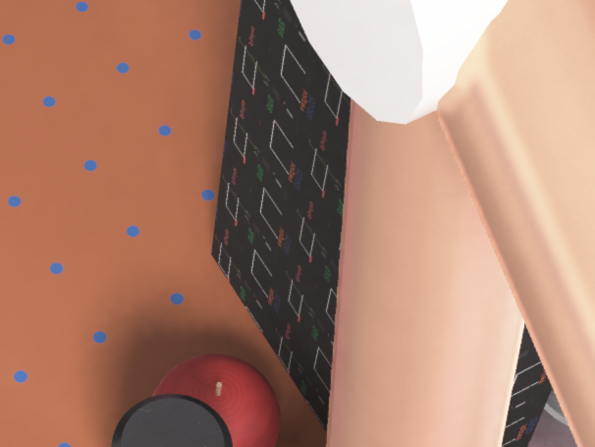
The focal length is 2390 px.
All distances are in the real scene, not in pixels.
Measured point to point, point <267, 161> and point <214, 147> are 176 millimeters apart.
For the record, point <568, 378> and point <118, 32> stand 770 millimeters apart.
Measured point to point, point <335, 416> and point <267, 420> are 349 millimeters apart.
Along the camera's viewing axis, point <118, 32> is 1326 millimeters out.
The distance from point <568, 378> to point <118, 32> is 770 millimeters.
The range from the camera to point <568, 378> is 588 millimeters.
